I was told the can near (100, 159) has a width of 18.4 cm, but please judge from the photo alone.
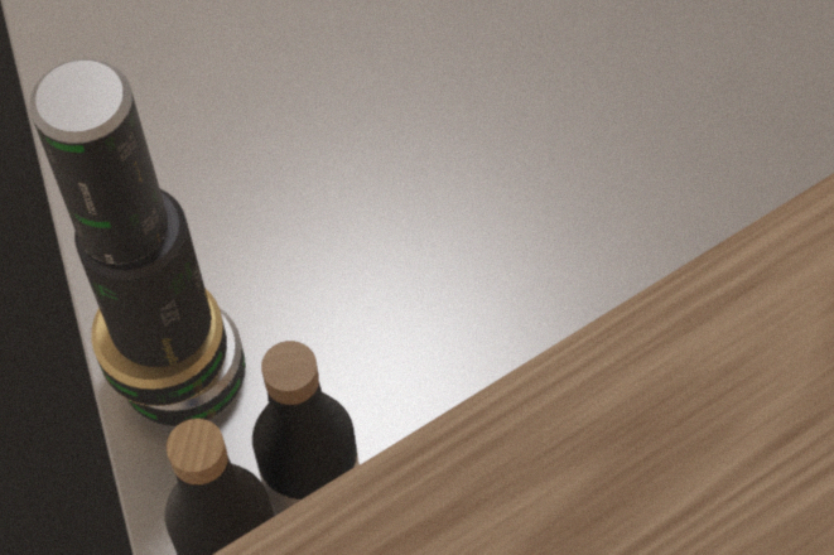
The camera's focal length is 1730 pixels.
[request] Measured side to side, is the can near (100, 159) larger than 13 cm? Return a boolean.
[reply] False
